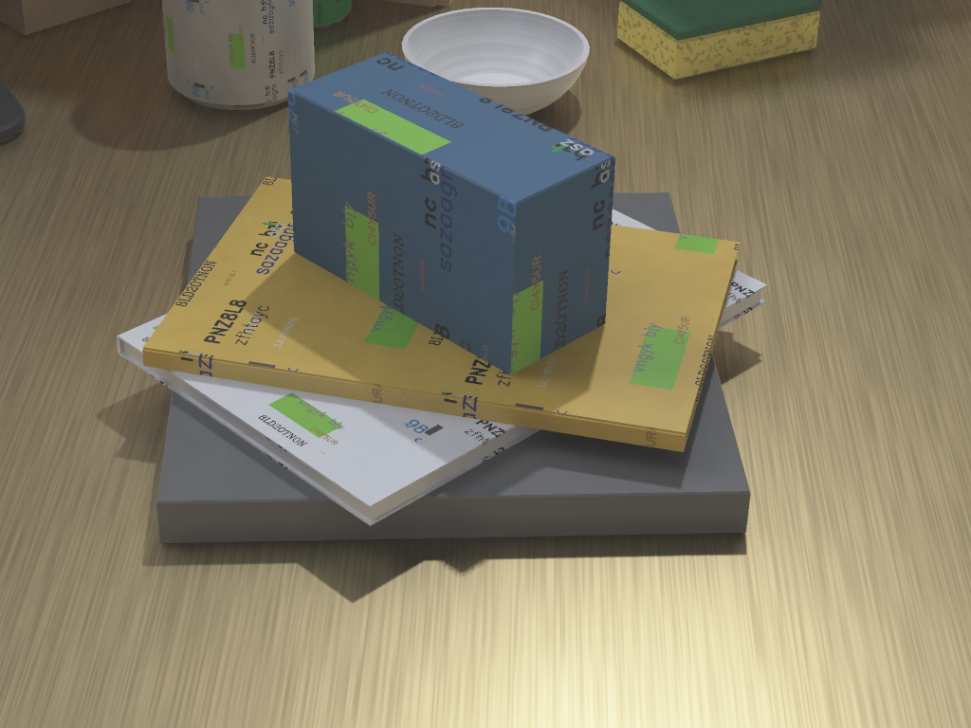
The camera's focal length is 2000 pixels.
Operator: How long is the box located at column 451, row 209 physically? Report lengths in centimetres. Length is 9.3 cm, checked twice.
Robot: The stated value is 9.3 centimetres.
